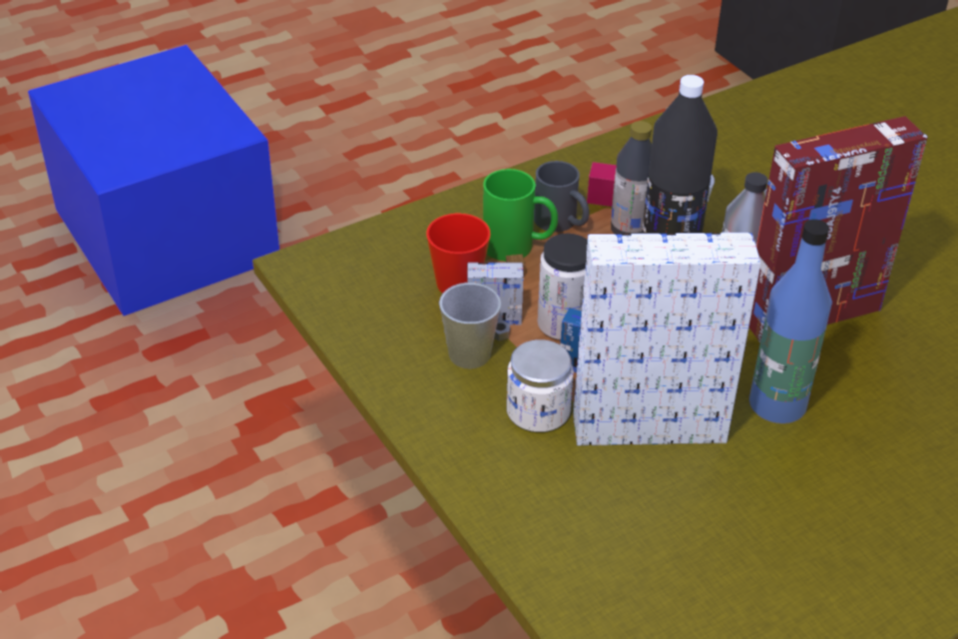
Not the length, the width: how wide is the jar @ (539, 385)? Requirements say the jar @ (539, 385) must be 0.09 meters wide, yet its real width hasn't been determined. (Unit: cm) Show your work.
Distance from the camera ~ 182.7 cm
Endpoints: (508, 384), (571, 386)
Size in the image = sqrt((571 - 508)**2 + (386 - 384)**2) = 63 px
Focal length ~ 1430 px
Real size = distance from the camera * size in the image / focal length = 182.7 * 63 / 1430 = 8.0 cm
